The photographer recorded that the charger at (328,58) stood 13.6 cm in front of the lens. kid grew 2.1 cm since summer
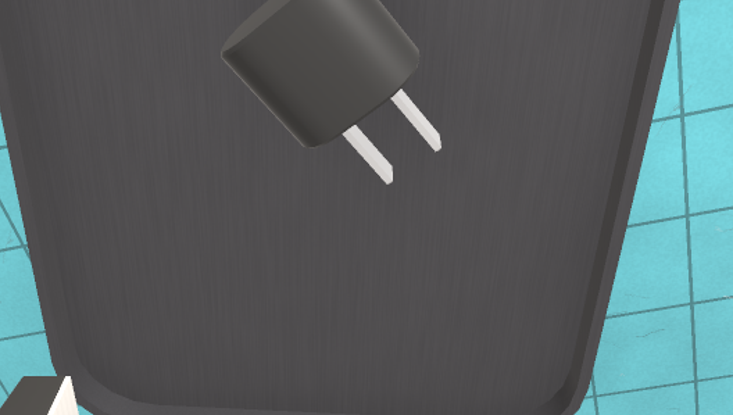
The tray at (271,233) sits 18.3 cm from the camera.
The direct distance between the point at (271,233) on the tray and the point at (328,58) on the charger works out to 6 cm.
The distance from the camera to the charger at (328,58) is 13.6 cm.
